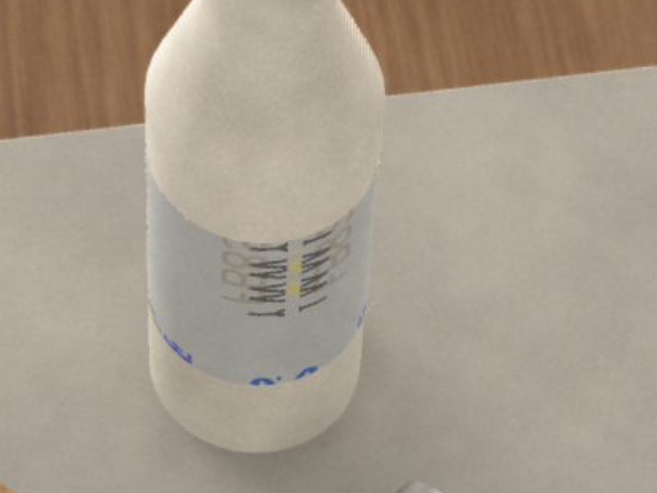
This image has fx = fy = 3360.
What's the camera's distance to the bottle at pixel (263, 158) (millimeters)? 814 mm
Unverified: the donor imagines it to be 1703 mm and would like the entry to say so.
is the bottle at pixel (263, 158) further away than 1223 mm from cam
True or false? false
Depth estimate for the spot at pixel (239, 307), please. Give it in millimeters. 870 mm
